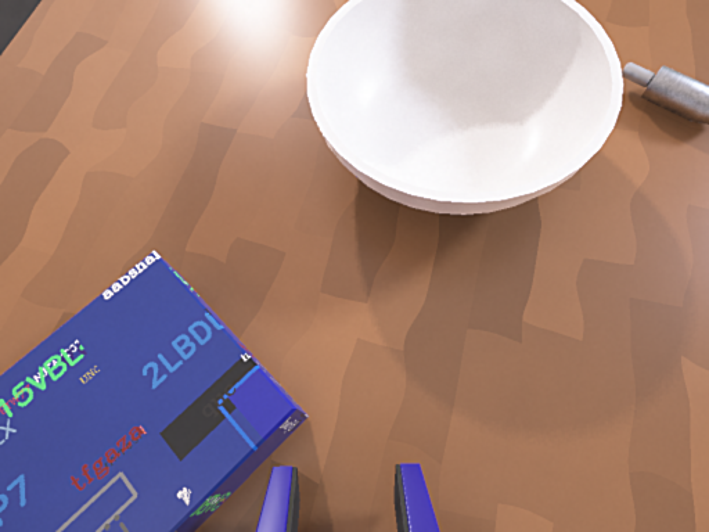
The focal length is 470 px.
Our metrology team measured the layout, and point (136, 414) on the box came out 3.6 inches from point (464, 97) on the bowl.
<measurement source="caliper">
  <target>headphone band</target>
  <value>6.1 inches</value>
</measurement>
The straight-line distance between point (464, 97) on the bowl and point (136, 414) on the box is 3.6 inches.
